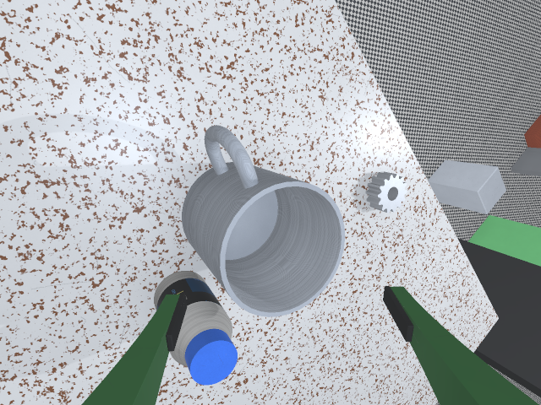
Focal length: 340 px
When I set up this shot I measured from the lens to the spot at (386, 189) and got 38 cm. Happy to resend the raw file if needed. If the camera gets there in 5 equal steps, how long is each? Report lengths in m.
0.076
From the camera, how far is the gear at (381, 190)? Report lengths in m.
0.377
